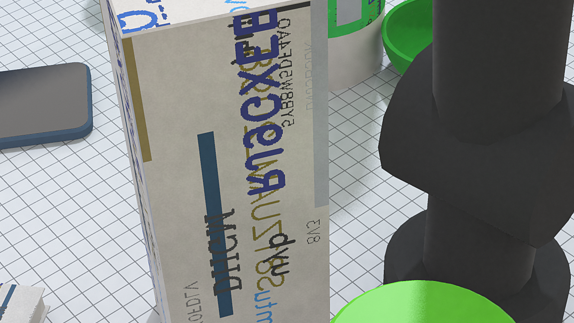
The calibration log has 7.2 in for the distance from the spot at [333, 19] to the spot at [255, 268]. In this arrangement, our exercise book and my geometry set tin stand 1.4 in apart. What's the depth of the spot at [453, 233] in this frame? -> 13.3 in
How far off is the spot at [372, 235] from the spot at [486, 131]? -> 5.1 in
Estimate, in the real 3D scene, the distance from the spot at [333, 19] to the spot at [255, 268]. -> 7.2 in
